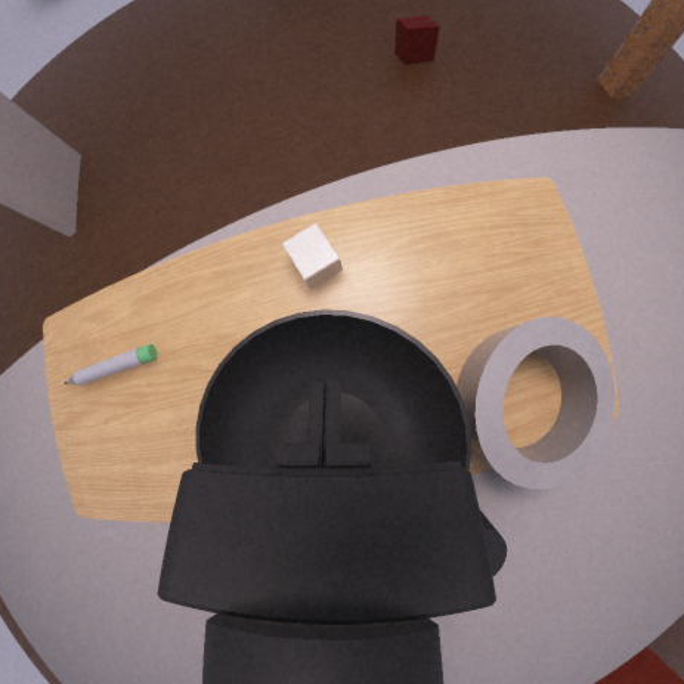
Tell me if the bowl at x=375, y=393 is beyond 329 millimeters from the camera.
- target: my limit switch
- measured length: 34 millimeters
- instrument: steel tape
nope
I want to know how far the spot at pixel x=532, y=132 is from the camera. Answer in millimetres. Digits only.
1026
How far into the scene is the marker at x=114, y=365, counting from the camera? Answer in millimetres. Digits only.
234
